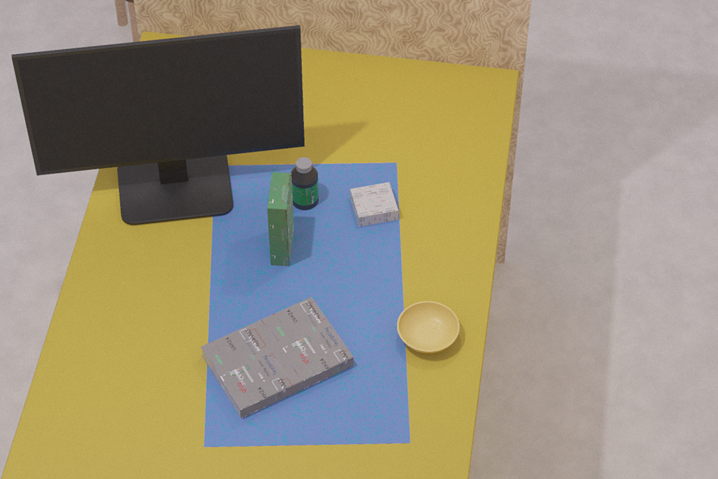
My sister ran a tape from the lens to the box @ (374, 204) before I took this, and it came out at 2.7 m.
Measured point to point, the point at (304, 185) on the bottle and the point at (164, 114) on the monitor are 0.24 m apart.
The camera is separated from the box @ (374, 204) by 2.7 m.
